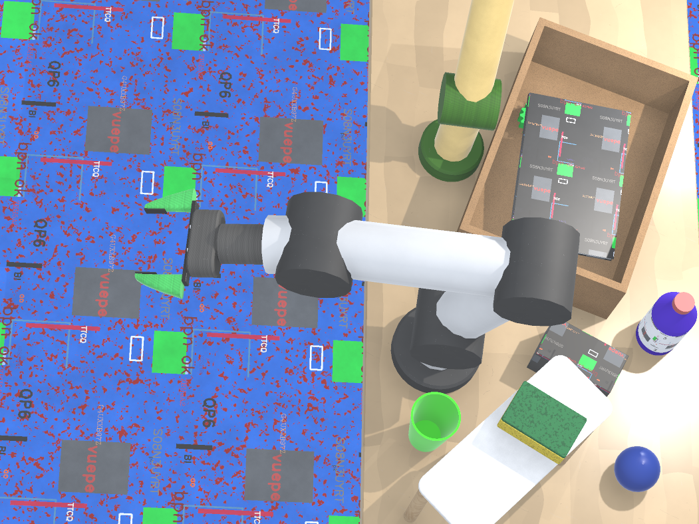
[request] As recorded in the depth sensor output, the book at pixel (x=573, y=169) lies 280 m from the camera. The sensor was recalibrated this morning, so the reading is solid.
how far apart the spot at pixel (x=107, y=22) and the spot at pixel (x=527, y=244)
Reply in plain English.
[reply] They're about 162 cm apart.
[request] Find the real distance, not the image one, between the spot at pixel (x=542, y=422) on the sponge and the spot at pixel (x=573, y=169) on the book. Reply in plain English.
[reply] Straight line: 51 cm.
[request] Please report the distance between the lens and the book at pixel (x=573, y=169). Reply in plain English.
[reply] Roughly 276 cm. The 280 m figure must have the wrong number or unit.
